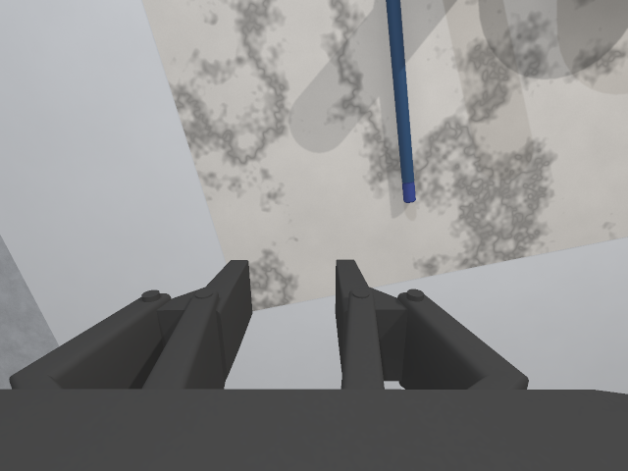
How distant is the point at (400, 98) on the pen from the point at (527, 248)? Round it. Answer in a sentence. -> The vector from the point at (400, 98) on the pen to the point at (527, 248) has a length of 15 cm.
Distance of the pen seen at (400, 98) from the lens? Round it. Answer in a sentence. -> The distance from the camera to the pen seen at (400, 98) is 19 cm.
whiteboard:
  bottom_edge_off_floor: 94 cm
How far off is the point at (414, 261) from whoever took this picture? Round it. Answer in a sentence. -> The distance between the lens and the point at (414, 261) is 23 cm.
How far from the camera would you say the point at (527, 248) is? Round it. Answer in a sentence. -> Measured from the camera, the point at (527, 248) is 23 cm away.
